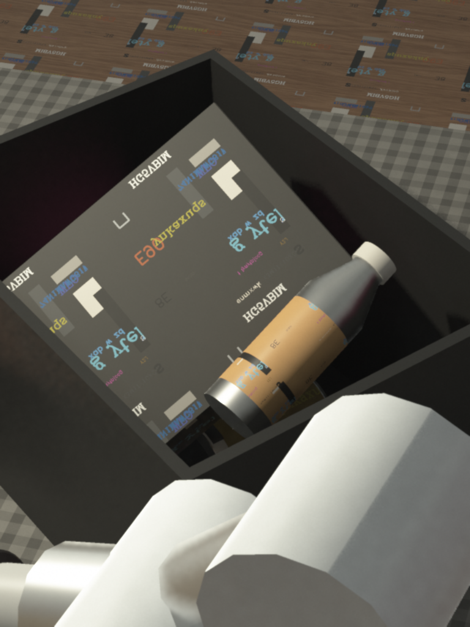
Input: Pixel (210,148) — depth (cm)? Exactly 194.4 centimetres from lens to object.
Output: 194.4 centimetres.
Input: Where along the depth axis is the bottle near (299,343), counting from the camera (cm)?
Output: Approx. 182.2 centimetres.
